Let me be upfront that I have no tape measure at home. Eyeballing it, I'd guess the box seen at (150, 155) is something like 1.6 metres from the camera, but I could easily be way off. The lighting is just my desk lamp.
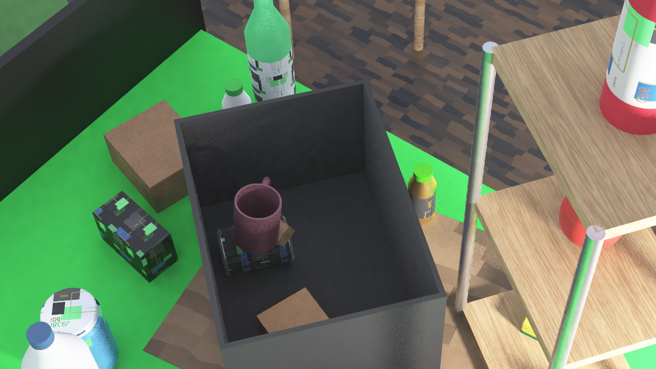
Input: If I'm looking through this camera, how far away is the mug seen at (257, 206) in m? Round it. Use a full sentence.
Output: The camera is separated from the mug seen at (257, 206) by 1.51 metres.
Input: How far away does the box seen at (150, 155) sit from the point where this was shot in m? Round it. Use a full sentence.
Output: Relative to the camera, the box seen at (150, 155) sits at a depth of 1.67 metres.
